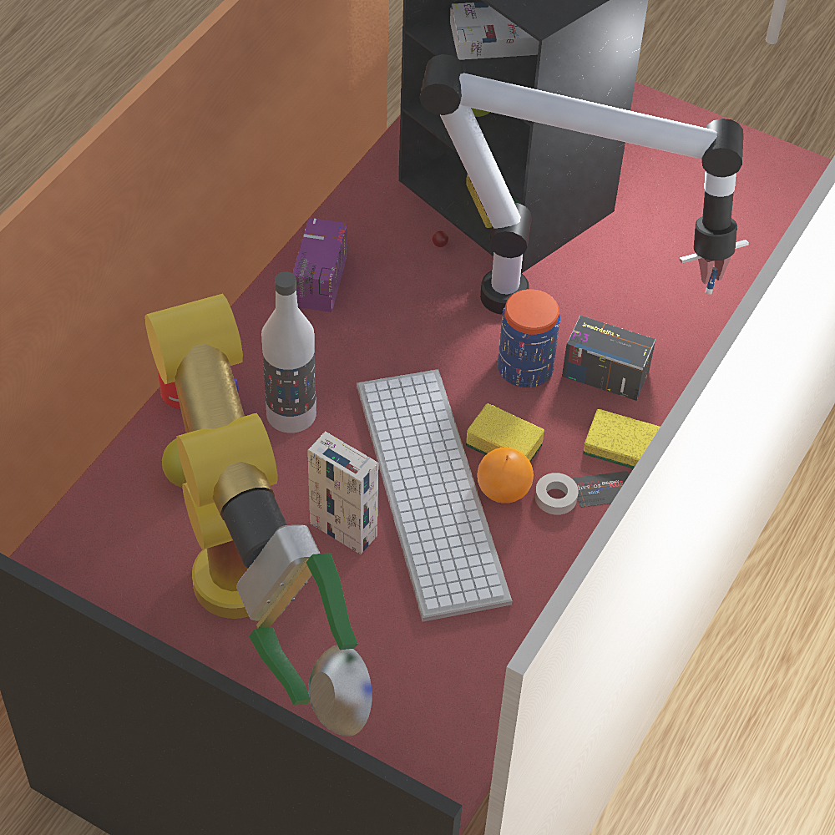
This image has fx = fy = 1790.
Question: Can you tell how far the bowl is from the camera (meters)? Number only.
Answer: 2

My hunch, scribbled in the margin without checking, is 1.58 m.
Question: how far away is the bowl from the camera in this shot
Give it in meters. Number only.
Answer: 2

